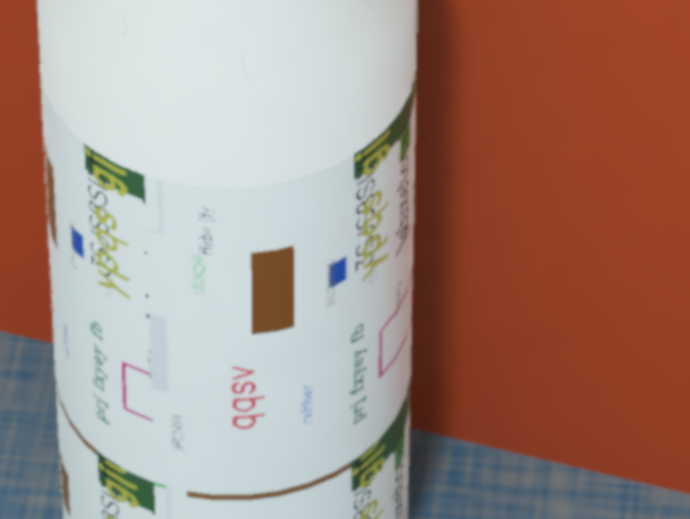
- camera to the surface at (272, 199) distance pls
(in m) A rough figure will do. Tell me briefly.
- Roughly 0.85 m from the viewpoint.
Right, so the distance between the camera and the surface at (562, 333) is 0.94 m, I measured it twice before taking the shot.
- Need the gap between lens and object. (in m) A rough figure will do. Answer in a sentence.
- That's 0.94 m.
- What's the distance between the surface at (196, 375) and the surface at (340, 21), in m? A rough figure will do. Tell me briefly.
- Straight line: 0.08 m.
